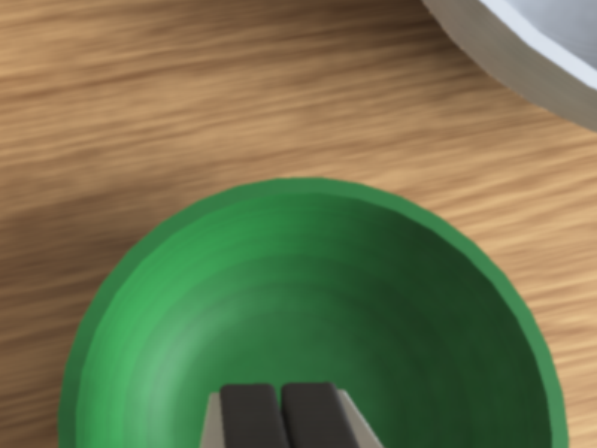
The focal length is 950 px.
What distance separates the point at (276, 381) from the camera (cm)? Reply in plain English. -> Close to 18.6 cm.
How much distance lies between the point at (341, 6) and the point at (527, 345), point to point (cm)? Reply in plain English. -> About 8.5 cm, straight-line.
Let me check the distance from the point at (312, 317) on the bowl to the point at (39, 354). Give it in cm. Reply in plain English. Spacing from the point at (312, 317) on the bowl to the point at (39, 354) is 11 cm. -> 11 cm, as you mentioned.
